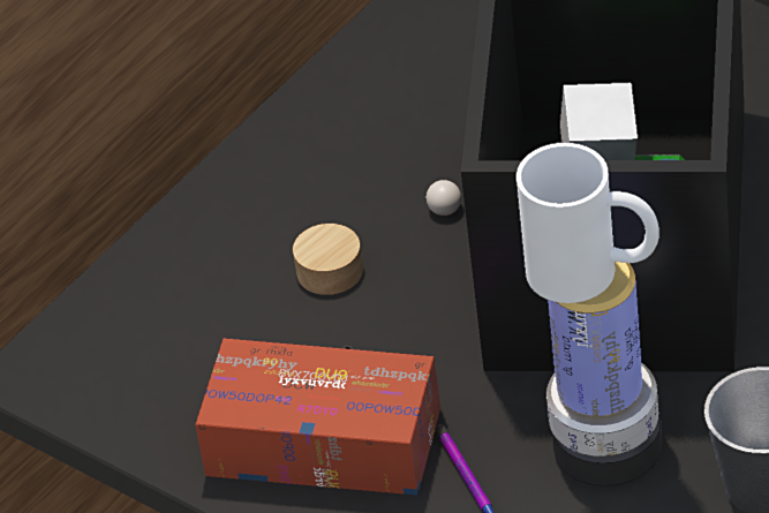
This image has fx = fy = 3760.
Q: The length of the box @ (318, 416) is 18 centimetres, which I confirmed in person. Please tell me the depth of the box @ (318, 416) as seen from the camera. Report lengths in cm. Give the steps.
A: Actual size = 18.0 cm (given)
Edges: (201, 405), (434, 426)
Size in pixels = √((434 − 201)² + (426 − 405)²) = 234 px
Depth = focal length × actual size ÷ size in pixels = 3760 × 18.0 ÷ 234 = 289.2 cm
